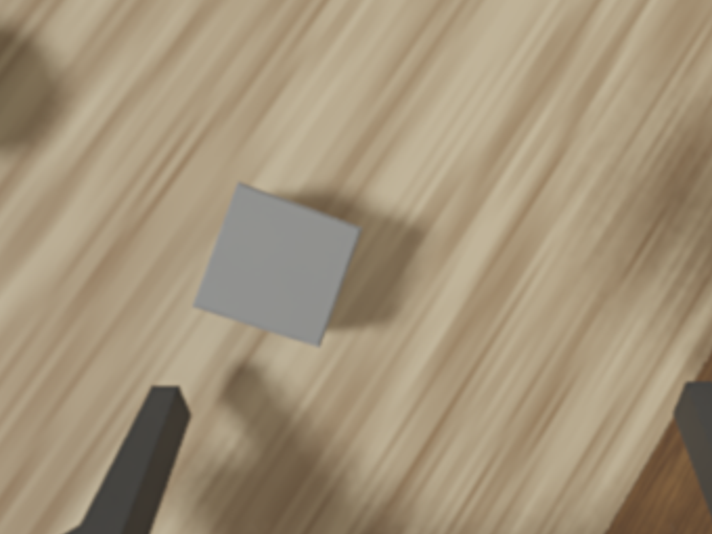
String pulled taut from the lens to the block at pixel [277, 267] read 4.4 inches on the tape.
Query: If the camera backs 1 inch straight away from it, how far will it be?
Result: 5.4 inches
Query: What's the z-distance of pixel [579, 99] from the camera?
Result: 5.6 inches
